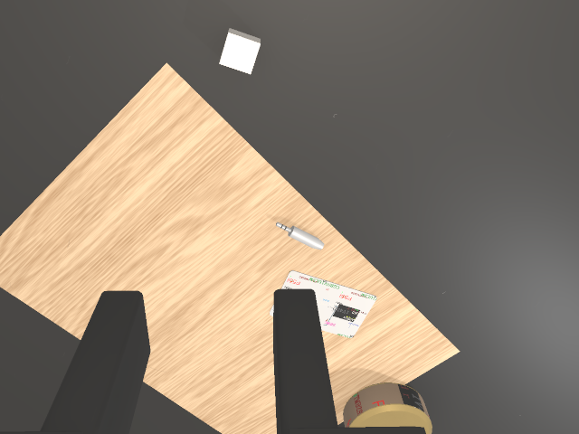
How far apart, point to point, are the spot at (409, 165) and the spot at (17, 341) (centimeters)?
39
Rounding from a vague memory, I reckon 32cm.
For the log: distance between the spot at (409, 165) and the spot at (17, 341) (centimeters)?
39
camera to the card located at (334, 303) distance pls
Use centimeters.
47.1
